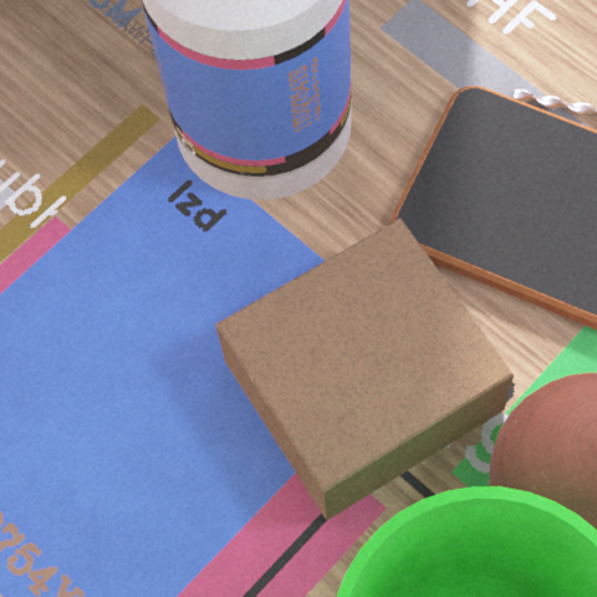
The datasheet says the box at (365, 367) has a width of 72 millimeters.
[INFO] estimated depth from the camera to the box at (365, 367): 424 millimeters
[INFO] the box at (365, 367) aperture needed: 72 millimeters
